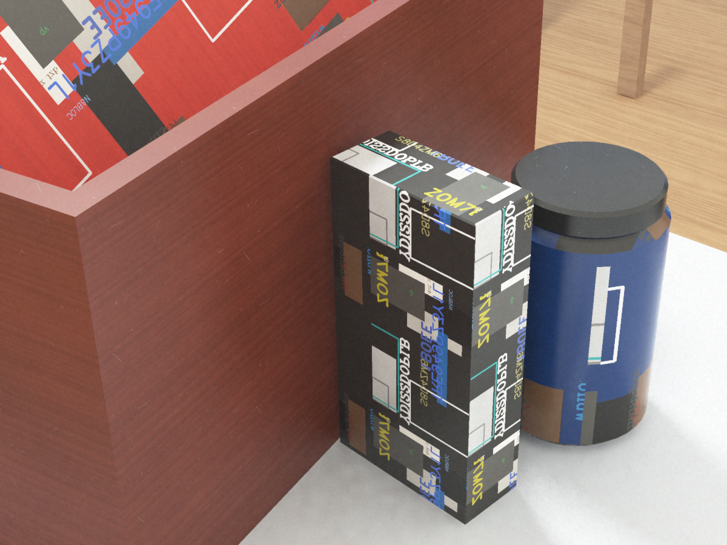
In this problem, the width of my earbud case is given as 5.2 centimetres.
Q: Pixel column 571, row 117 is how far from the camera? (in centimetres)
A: 260.4
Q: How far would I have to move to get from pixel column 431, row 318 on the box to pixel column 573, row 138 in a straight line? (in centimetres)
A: 199.8
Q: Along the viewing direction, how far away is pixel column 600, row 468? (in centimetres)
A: 66.3
